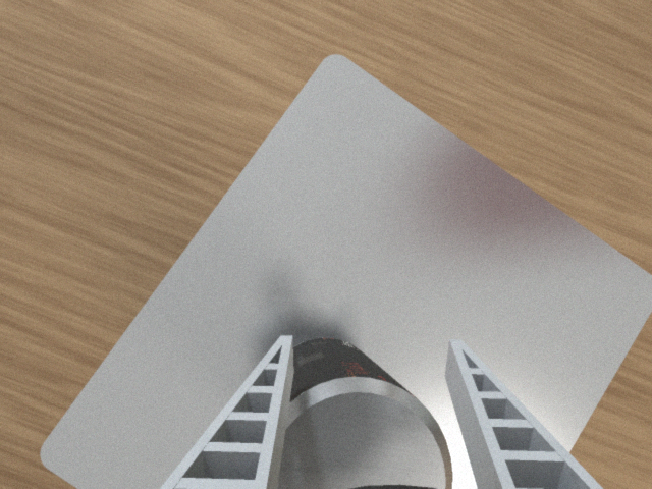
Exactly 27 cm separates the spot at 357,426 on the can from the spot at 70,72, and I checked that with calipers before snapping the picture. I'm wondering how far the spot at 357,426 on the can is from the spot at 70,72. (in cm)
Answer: 27 cm.
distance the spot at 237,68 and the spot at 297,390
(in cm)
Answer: 21.4 cm.
